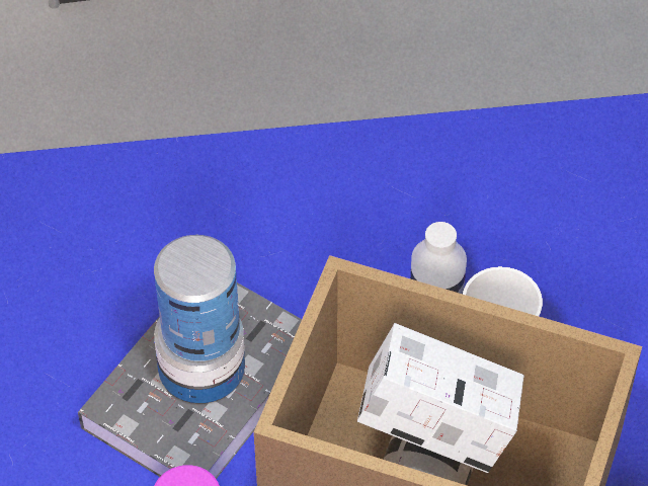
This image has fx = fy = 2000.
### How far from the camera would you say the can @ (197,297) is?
5.9 ft

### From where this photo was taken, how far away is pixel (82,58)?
10.7 ft

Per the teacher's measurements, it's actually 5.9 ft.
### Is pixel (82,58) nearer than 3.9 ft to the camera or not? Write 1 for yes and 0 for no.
0

